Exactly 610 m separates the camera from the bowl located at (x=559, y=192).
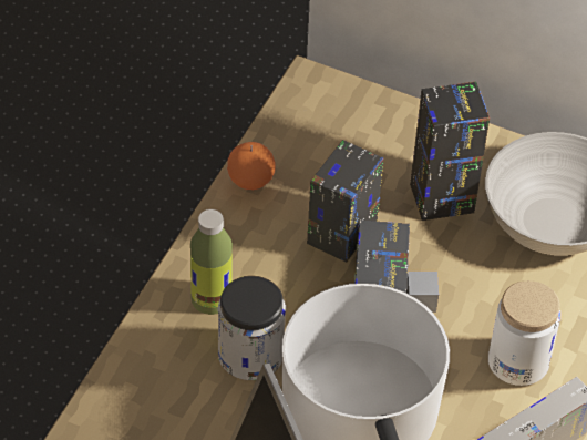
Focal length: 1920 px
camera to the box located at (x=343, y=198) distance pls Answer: Around 2.43 m.
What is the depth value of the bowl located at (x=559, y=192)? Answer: It looks closer to 2.59 m, so I'd double-check that 610 m.
